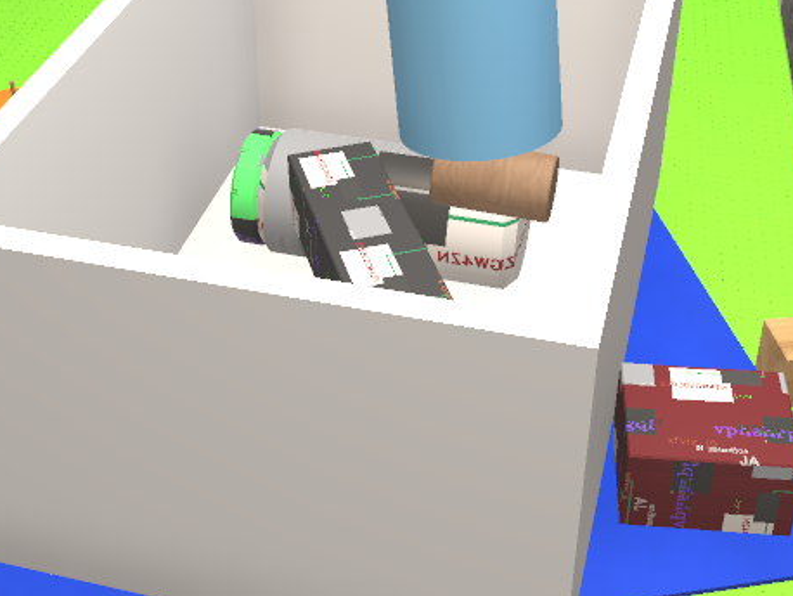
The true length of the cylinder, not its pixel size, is 5.9 centimeters.
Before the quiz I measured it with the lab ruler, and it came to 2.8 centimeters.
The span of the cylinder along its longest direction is 2.8 centimeters.
